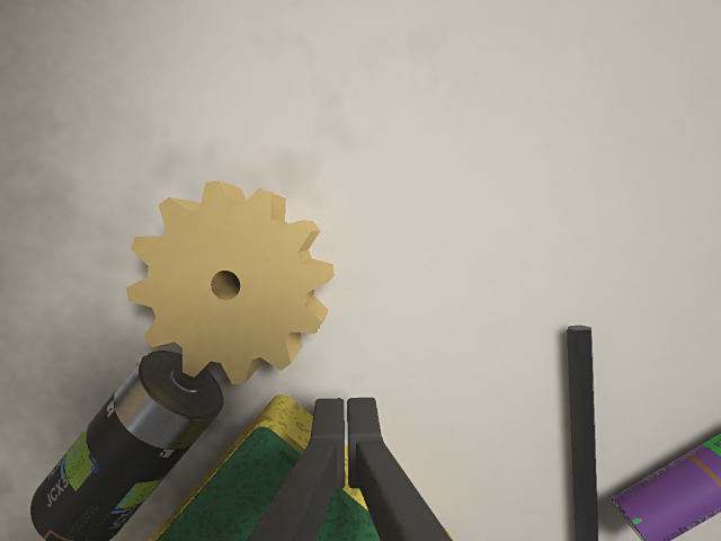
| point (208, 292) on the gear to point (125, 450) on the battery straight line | 4.4 cm |
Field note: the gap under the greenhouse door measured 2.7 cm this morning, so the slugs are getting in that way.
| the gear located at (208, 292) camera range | 10.4 cm |
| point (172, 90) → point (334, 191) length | 5.5 cm |
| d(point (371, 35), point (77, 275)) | 11.4 cm |
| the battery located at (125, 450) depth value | 9.9 cm |
